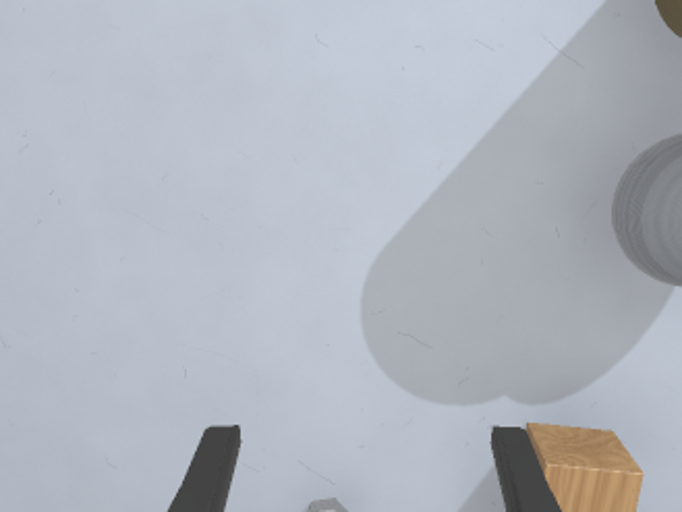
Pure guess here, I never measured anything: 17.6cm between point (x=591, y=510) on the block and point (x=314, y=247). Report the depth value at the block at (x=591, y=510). 26.4cm
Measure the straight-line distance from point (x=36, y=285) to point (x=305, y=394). 12.4cm
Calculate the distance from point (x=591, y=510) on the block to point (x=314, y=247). 15.3cm
